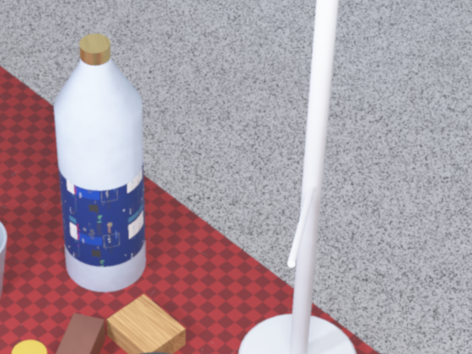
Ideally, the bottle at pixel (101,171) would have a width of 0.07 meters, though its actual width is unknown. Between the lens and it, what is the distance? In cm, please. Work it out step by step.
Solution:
Actual size ≈ 8.5 cm
Edges: (58, 163), (142, 161)
Size in the image = √((142 − 58)² + (163 − 161)²) = 84 px
Focal length ≈ 1530 px
Depth = focal length × actual size ÷ size in the image = 1530 × 8.5 ÷ 84 = 154.8 cm
